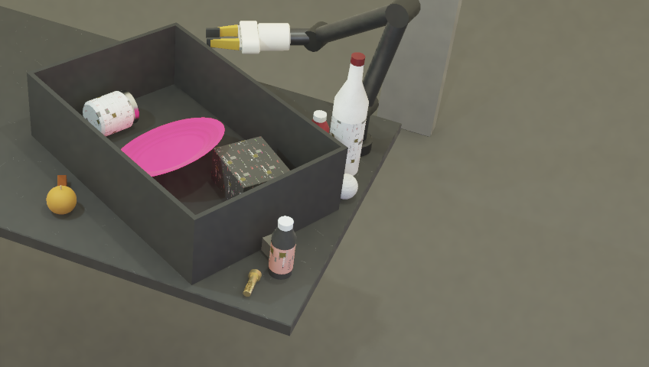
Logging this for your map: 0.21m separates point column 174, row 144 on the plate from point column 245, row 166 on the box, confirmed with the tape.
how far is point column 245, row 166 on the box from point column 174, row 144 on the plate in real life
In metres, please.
0.21m.
